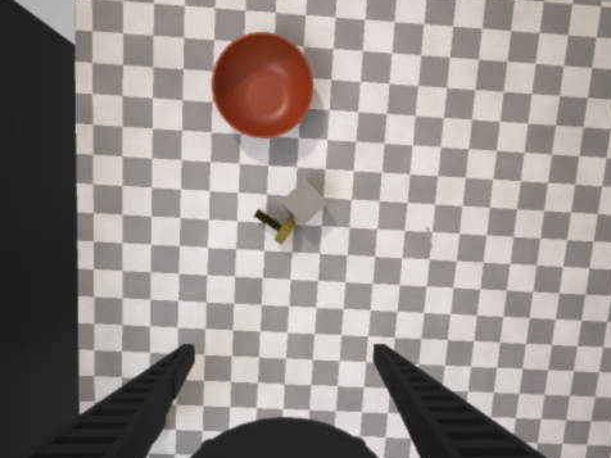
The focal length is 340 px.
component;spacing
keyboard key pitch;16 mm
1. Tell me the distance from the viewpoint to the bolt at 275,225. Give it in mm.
476
